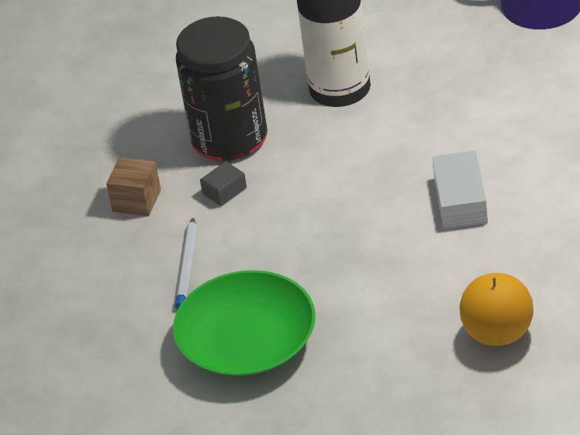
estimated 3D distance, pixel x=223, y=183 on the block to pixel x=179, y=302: 0.15 m
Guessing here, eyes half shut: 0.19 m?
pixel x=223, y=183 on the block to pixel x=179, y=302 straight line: 0.15 m
